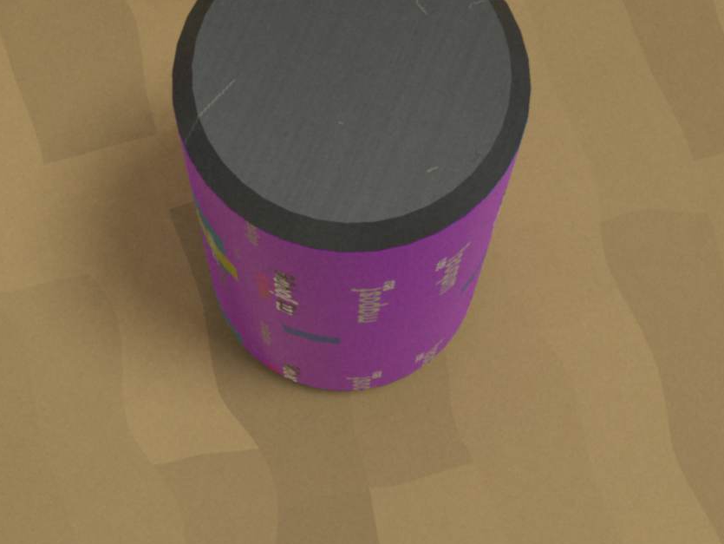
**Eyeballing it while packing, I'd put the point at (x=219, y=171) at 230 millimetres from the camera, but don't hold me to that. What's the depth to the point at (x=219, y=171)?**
The camera is 294 millimetres from the point at (x=219, y=171).

